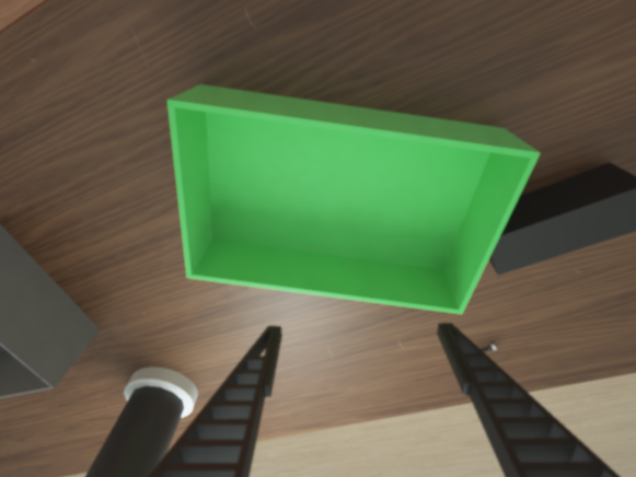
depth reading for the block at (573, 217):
10 inches.
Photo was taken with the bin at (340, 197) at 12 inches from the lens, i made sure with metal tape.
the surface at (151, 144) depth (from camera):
12 inches.
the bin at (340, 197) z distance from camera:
12 inches.
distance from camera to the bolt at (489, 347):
16 inches.
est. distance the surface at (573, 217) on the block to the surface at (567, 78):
4 inches.
